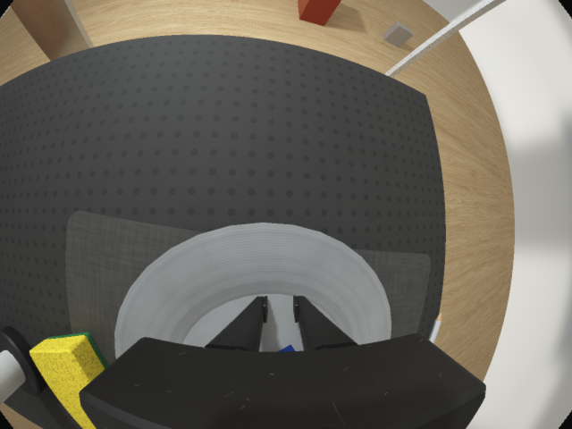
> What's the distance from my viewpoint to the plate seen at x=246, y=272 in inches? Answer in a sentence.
That's 5.9 inches.
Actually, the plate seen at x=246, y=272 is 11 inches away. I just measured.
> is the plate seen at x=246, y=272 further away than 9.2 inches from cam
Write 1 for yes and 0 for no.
1
